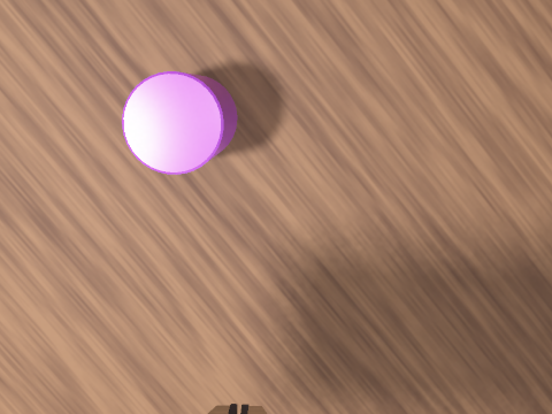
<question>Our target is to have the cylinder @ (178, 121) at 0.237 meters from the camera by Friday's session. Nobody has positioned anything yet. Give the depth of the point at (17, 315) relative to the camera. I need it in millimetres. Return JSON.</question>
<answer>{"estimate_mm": 268}</answer>
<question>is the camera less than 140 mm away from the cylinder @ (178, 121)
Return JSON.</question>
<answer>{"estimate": false}</answer>
